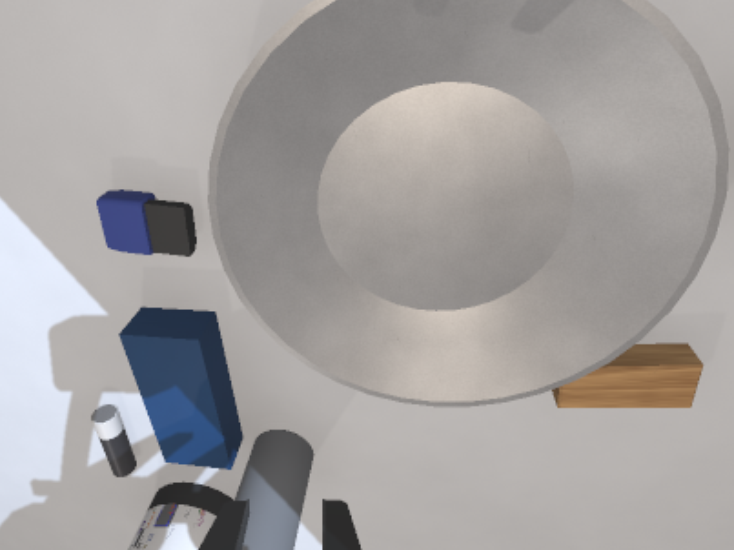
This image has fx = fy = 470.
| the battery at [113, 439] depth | 0.266 m |
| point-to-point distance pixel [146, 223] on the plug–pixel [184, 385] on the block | 0.082 m |
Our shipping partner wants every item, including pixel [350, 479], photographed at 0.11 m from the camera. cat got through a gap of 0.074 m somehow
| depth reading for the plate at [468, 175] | 0.17 m |
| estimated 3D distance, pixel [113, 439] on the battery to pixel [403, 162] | 0.232 m |
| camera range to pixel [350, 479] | 0.283 m |
